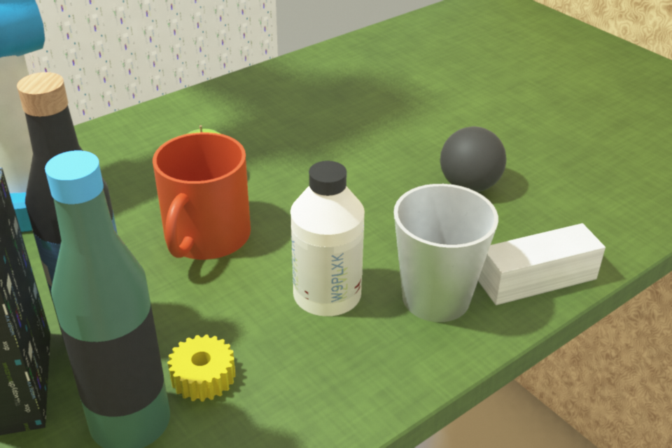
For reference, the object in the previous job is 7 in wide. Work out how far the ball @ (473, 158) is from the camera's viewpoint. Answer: Measured from the camera, the ball @ (473, 158) is 32 in away.
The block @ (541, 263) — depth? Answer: The depth of the block @ (541, 263) is 28 in.
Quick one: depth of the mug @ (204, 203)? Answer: The range from the camera to the mug @ (204, 203) is 29 in.
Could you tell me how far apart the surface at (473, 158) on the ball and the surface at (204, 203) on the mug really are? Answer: Measured point to point, the surface at (473, 158) on the ball and the surface at (204, 203) on the mug are 11 in apart.
